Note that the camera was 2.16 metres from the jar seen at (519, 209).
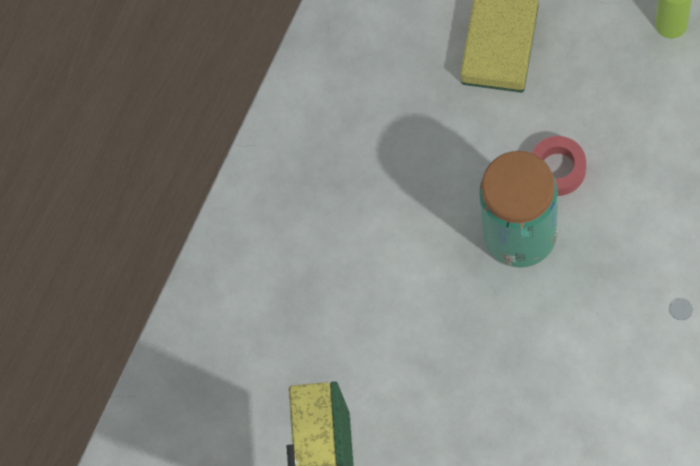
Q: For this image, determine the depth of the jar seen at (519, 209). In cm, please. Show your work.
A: Depth = 216.0 cm (as stated)
So the depth is 216.0 cm.
